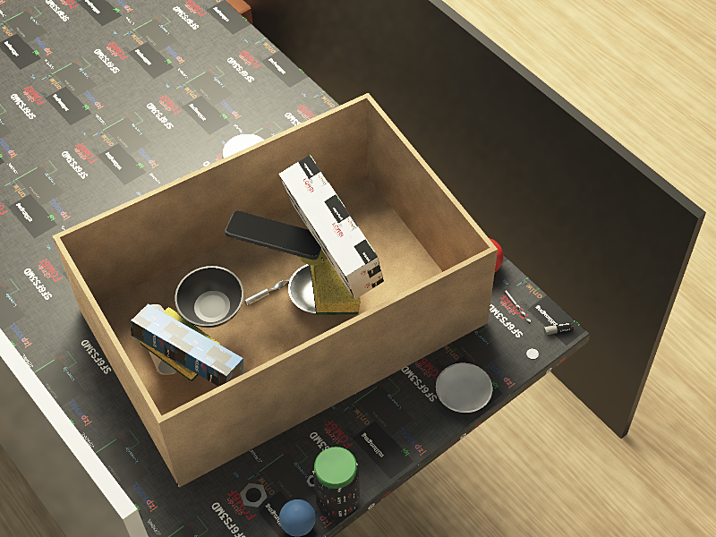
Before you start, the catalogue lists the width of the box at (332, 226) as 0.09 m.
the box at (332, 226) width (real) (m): 0.09
